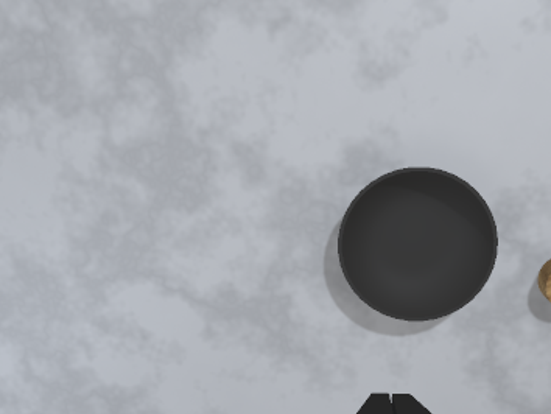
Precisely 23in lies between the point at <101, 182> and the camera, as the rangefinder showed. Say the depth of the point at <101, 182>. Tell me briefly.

You said it's 23in.

